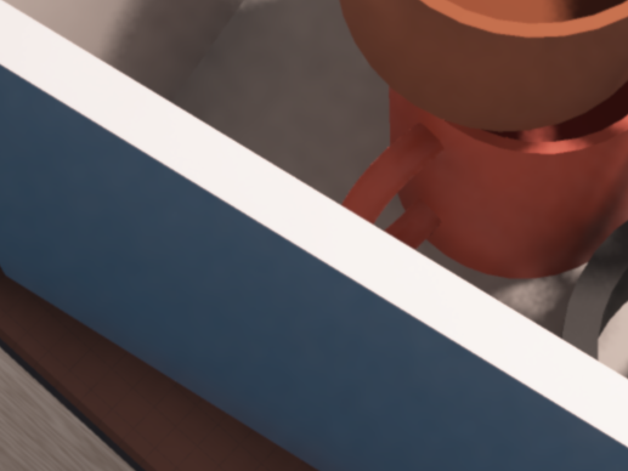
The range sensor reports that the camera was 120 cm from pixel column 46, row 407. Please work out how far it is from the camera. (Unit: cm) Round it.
From what you told me, 120 cm.
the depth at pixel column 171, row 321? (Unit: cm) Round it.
48 cm from the camera.
